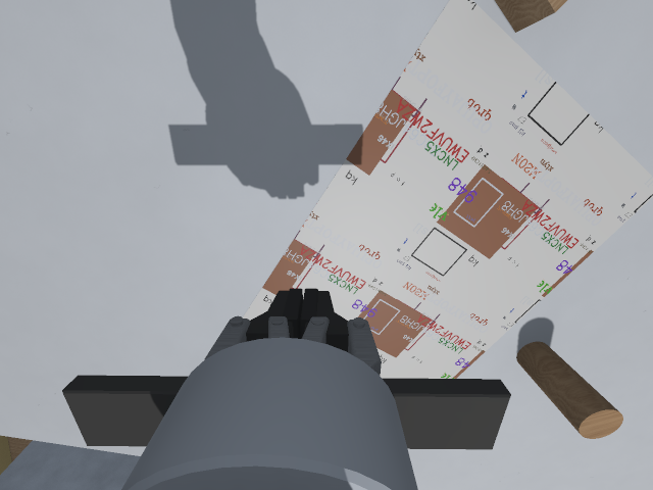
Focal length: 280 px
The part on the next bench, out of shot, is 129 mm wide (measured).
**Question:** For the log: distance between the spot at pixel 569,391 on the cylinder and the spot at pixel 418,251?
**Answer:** About 157 mm.

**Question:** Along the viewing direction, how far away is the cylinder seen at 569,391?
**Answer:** About 214 mm.

